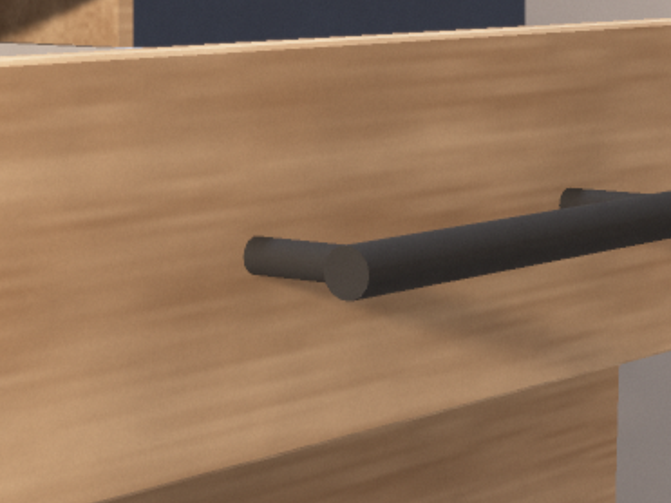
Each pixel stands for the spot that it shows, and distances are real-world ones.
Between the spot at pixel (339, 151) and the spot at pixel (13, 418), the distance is 0.11 m.
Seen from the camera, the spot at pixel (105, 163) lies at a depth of 0.48 m.
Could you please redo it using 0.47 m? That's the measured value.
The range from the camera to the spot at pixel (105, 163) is 0.47 m.
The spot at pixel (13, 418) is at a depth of 0.46 m.
